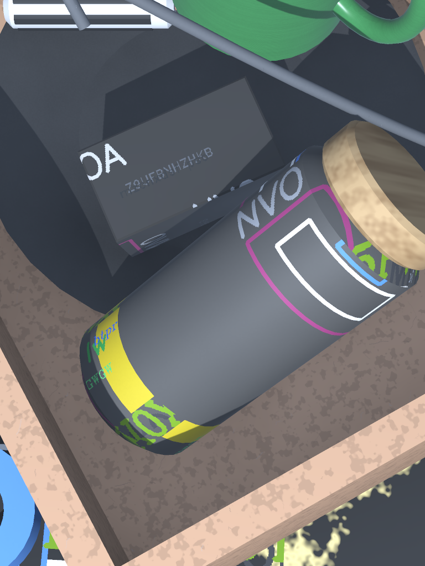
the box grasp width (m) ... 0.07
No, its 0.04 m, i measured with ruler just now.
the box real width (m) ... 0.04
